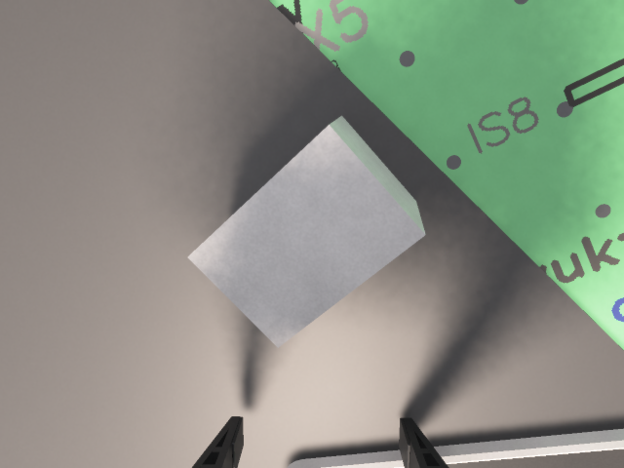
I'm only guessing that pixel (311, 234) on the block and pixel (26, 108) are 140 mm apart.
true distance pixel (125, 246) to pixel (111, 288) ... 18 mm
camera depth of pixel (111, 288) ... 165 mm
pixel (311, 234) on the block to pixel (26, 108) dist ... 108 mm
